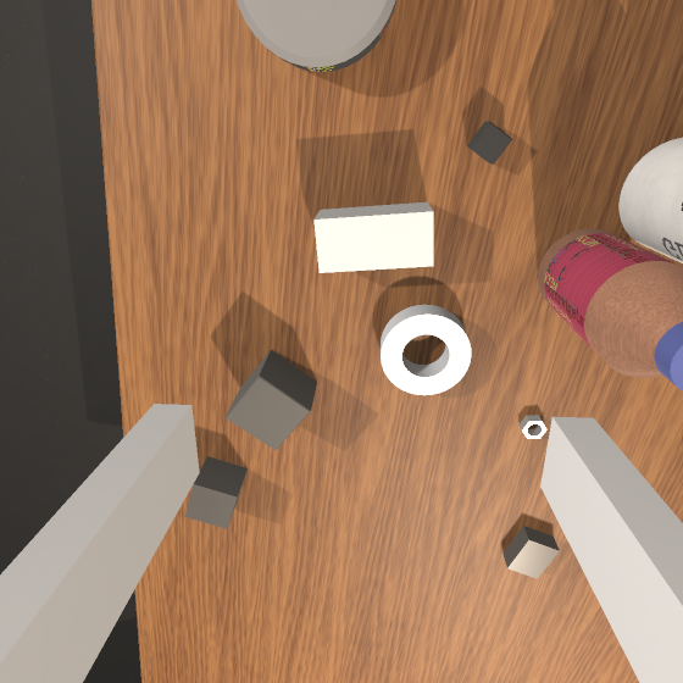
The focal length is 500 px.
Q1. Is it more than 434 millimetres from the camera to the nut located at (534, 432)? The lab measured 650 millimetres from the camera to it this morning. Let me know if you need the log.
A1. yes

